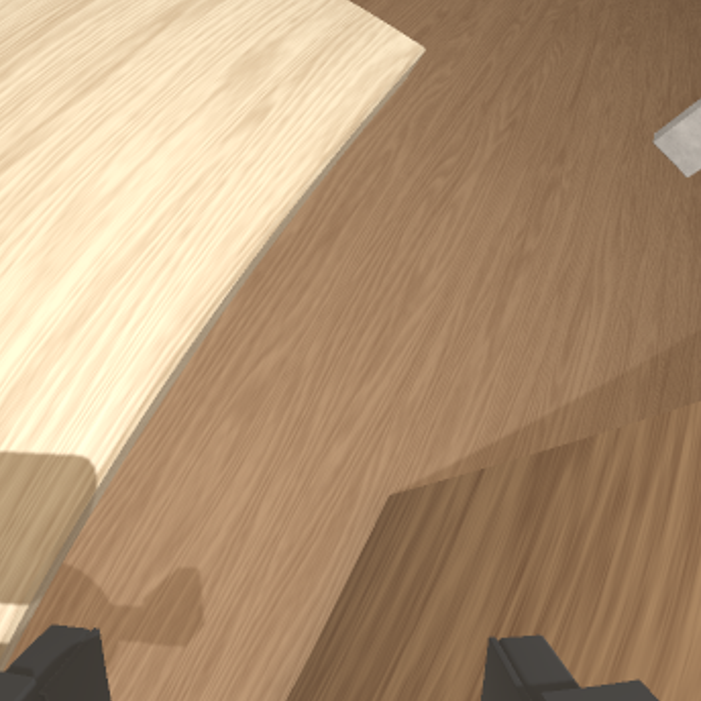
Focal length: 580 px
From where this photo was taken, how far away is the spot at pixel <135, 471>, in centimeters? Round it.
75 centimeters
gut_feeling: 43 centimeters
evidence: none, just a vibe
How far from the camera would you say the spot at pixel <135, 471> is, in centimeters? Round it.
75 centimeters
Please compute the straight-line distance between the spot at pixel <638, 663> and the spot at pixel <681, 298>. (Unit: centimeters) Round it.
138 centimeters
